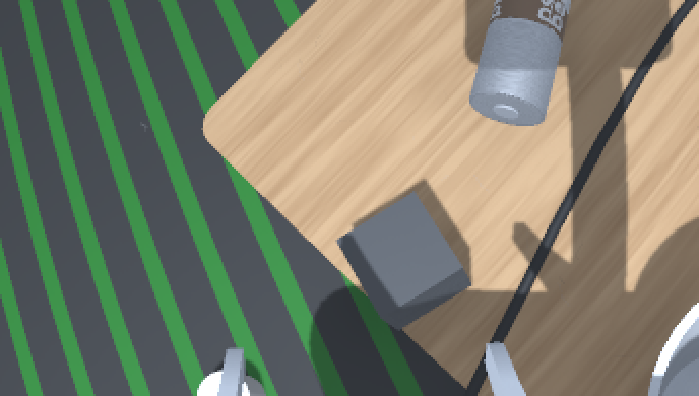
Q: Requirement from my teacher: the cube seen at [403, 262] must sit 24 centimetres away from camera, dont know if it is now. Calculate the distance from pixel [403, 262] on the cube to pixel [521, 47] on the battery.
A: Approx. 10 centimetres
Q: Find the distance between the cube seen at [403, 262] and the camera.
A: Approx. 29.1 centimetres
